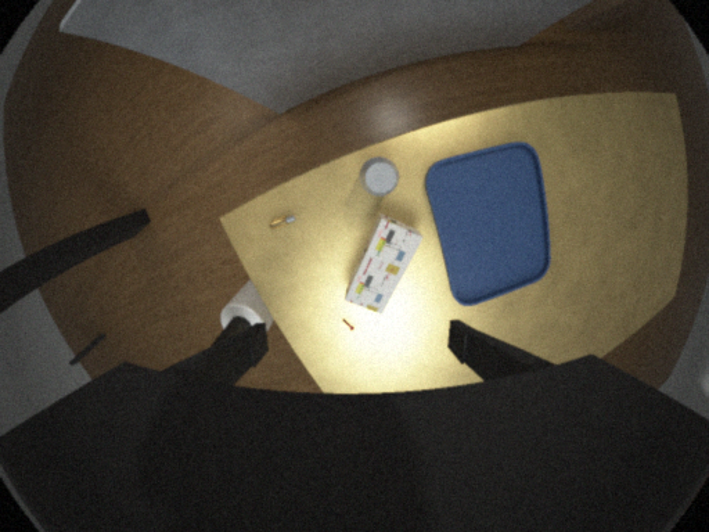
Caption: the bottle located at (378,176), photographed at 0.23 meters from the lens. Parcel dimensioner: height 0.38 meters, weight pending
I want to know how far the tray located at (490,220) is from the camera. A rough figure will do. 0.33 meters
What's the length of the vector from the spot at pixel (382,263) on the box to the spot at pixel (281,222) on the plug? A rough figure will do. 0.15 meters
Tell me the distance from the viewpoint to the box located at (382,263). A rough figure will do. 0.33 meters
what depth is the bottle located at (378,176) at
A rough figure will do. 0.23 meters
